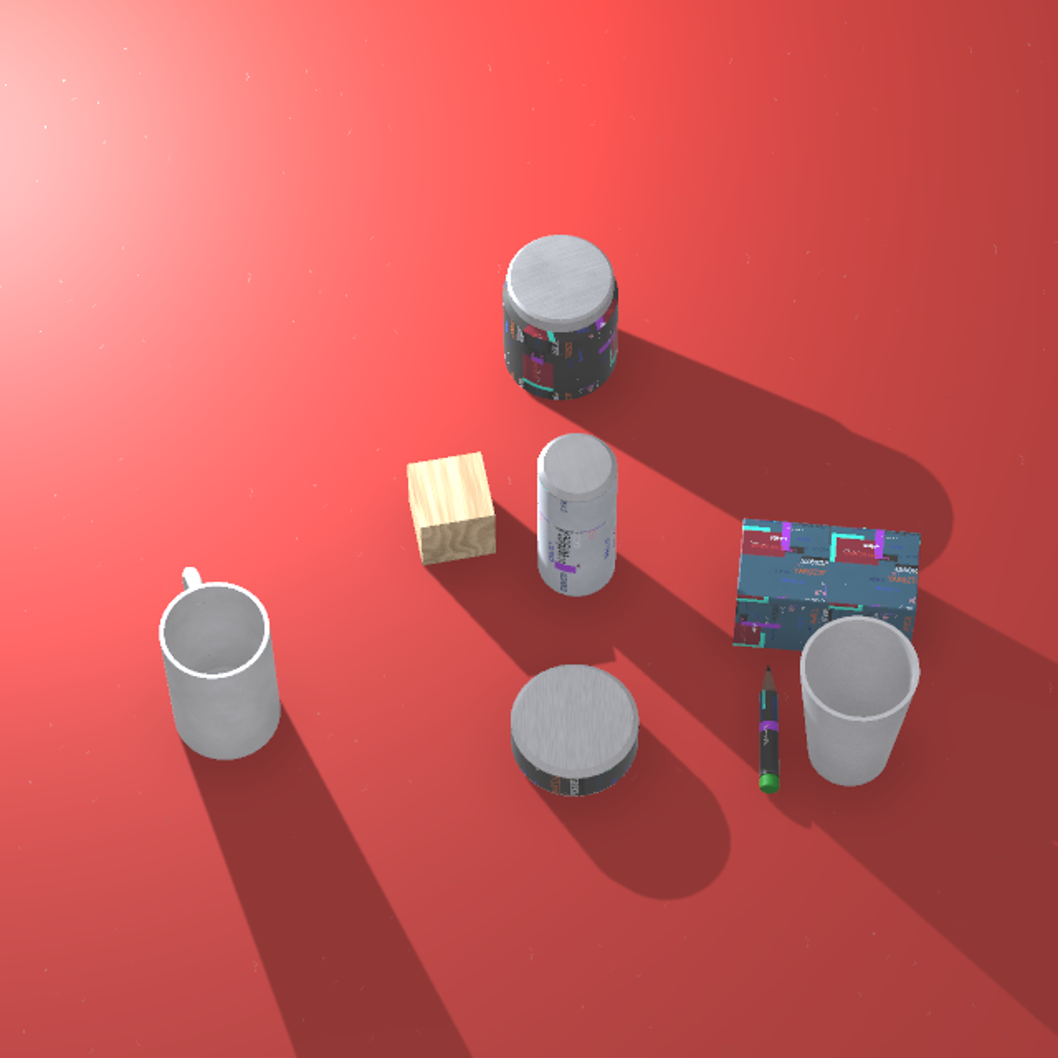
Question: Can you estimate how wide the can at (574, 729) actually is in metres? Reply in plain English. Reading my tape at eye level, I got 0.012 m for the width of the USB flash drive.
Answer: Probably around 0.08 m.

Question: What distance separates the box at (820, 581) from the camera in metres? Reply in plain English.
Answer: The depth is 2.59 m.

